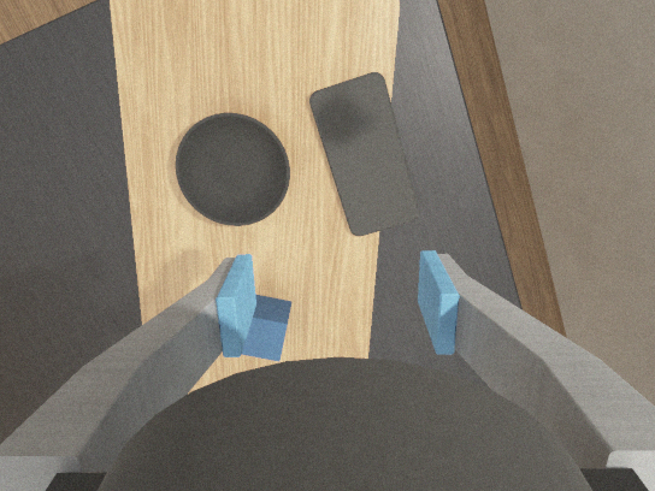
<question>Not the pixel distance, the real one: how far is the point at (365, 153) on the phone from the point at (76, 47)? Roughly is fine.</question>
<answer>27 cm</answer>
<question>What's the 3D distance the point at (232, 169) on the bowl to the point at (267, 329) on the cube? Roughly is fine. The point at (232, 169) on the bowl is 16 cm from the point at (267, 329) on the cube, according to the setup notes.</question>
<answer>16 cm</answer>
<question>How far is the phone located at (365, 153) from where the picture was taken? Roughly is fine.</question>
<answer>40 cm</answer>
